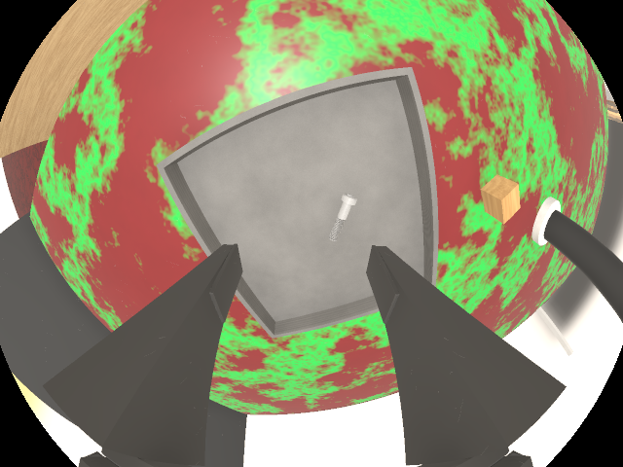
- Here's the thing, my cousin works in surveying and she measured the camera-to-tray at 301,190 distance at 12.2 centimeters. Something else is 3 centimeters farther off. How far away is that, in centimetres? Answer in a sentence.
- Going by the figure you gave, it's 15.2 centimeters.
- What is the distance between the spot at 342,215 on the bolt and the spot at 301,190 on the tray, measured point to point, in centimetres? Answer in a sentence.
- I get 2.9 centimeters.
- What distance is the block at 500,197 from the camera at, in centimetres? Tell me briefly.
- Depth: 10.6 centimeters.
